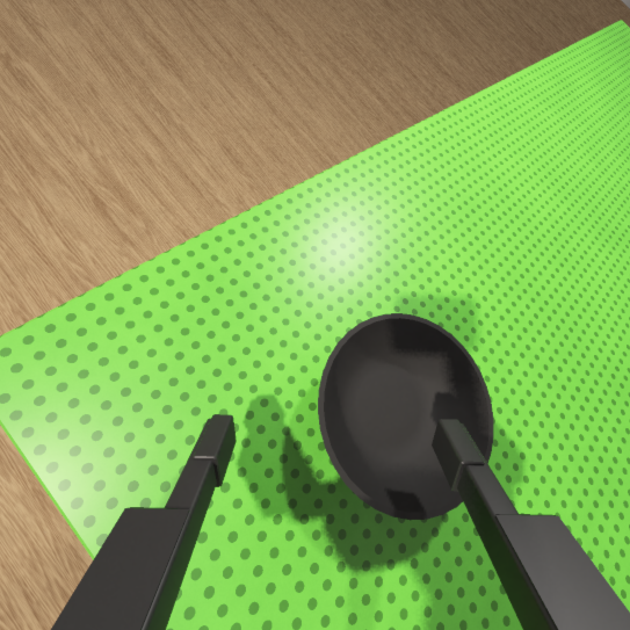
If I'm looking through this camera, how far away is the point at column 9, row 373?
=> 5.3 inches
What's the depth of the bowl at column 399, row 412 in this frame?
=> 6.6 inches
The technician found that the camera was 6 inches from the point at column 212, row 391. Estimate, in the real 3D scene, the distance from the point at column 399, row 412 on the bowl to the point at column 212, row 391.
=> 4.3 inches
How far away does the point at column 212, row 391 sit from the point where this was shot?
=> 6 inches
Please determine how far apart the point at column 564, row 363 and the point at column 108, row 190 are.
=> 43.4 inches
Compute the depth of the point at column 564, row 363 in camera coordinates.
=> 8.6 inches
